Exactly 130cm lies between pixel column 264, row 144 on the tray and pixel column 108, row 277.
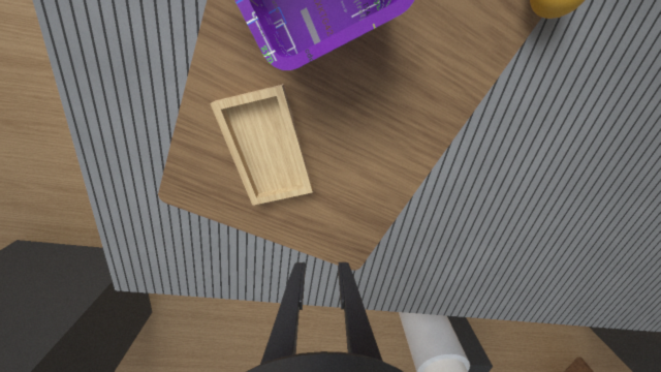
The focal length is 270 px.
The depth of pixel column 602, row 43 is 21.2cm.
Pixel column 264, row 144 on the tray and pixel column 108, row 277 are 130cm apart.
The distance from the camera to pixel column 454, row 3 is 19.5cm.
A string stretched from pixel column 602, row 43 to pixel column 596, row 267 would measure 26.2cm.
